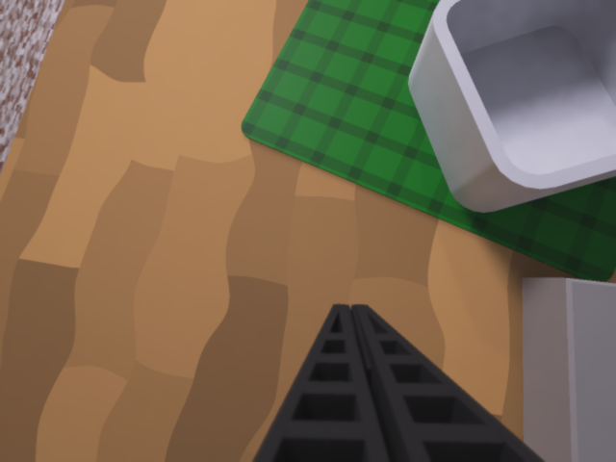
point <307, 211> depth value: 17.2cm
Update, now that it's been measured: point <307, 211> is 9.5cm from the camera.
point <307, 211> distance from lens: 9.5cm
